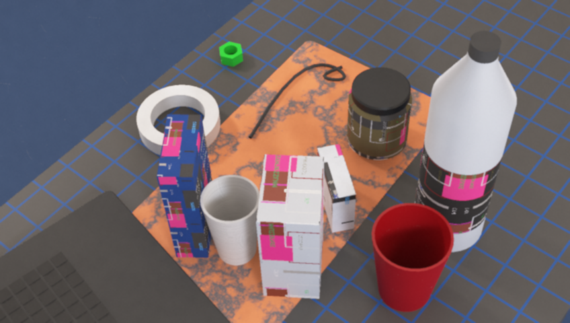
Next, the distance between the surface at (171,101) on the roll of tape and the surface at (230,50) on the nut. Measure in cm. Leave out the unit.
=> 13.5
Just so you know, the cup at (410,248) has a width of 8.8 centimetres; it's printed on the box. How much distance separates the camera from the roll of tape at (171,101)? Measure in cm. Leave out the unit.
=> 124.1
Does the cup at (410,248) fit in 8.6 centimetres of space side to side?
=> no
